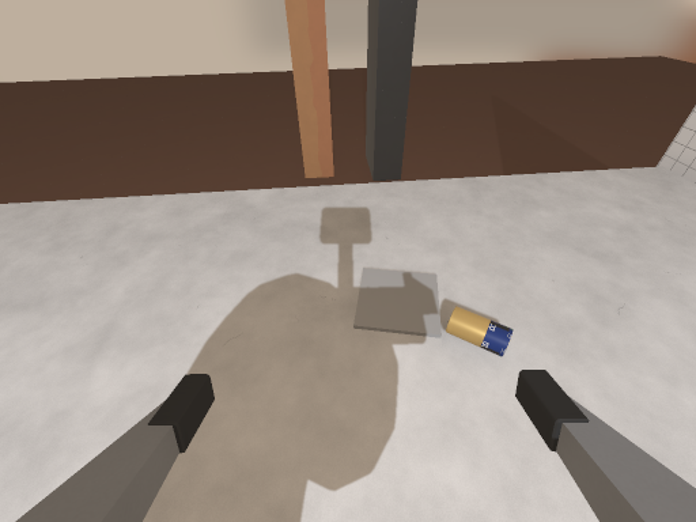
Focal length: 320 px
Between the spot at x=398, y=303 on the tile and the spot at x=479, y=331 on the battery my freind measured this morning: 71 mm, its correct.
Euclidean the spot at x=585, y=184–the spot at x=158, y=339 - 554 mm
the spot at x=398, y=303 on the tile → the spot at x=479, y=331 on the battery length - 71 mm
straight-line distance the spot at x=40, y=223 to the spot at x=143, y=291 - 226 mm
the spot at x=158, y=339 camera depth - 270 mm
